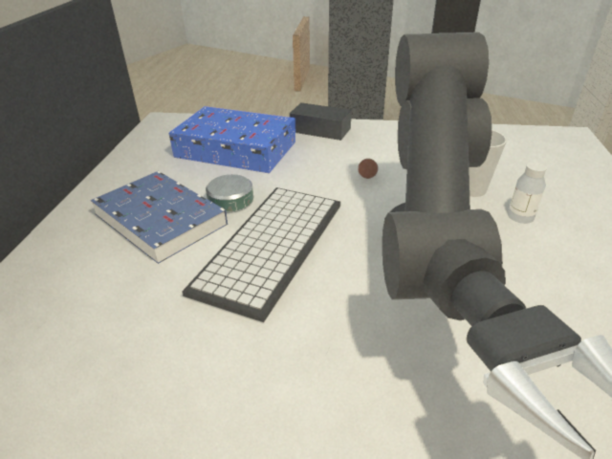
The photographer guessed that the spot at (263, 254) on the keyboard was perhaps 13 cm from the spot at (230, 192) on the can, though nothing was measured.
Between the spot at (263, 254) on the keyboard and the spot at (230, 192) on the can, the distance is 16.7 cm.
